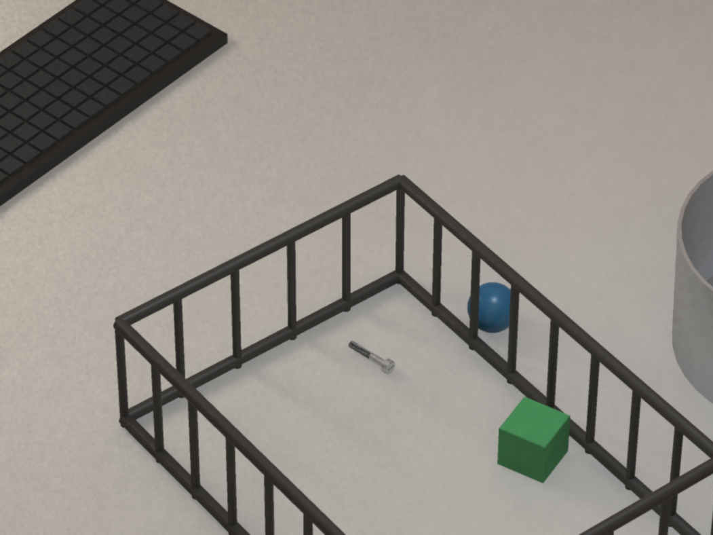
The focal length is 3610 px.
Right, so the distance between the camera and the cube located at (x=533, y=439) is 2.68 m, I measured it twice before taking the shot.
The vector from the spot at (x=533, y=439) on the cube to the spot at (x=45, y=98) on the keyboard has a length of 0.57 m.
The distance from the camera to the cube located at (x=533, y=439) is 2.68 m.
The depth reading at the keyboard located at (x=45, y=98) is 3 m.
